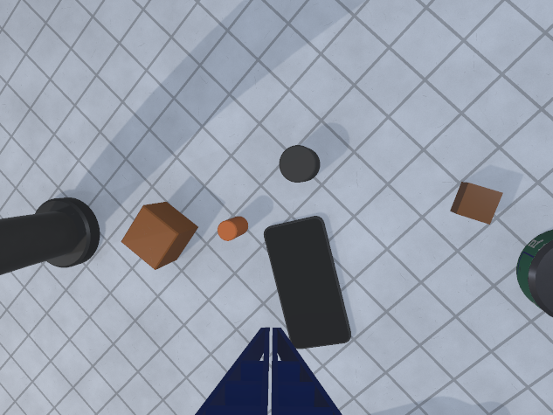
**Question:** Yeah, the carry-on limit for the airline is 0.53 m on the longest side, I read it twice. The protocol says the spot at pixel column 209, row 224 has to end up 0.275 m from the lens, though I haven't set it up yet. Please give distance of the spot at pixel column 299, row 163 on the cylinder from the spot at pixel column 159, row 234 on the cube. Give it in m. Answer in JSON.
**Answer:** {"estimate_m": 0.169}

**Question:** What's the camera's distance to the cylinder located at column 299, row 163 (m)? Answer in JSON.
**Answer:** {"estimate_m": 0.365}

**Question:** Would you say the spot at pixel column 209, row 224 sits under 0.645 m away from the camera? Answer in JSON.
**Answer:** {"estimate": true}

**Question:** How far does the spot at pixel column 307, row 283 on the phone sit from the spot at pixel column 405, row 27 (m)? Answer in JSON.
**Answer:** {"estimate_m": 0.284}

